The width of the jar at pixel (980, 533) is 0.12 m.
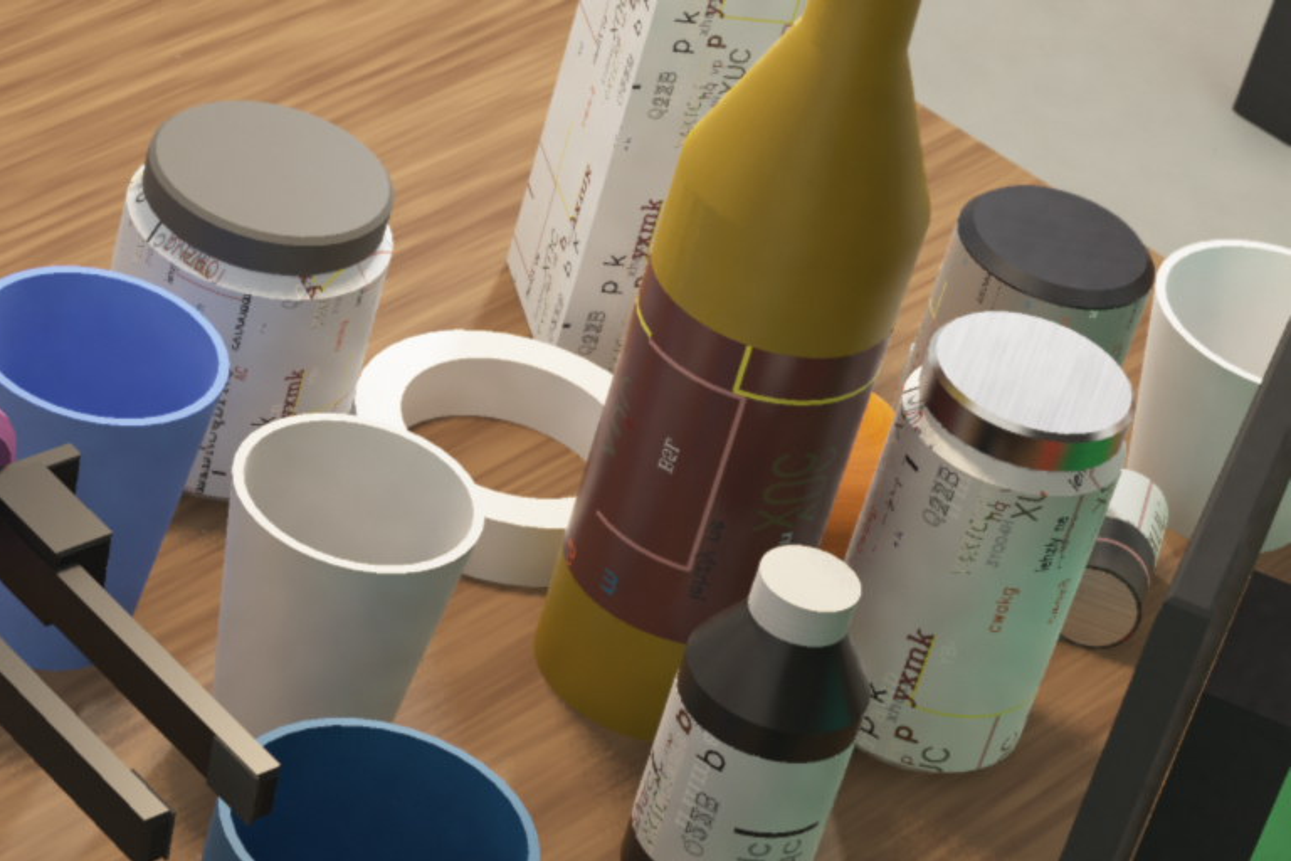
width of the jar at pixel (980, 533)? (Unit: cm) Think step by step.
Physical size = 12.0 cm, as given
There's nothing to calculate: the width is 12.0 cm.
